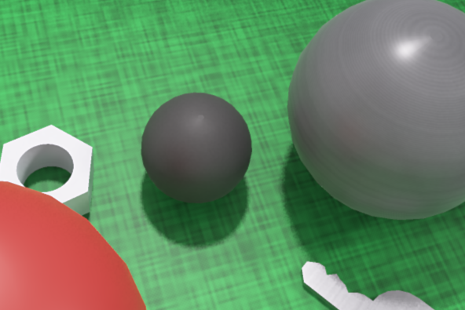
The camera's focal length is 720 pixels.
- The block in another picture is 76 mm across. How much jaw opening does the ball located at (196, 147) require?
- 32 mm.
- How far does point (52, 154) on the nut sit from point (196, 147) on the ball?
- 50 mm.
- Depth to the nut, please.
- 220 mm.
